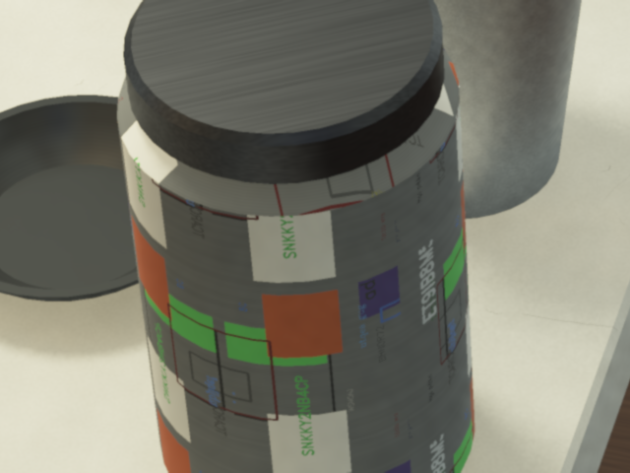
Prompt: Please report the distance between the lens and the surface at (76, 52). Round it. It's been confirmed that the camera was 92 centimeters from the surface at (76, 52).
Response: 92 centimeters

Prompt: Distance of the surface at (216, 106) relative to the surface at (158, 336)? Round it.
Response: Approx. 7 centimeters

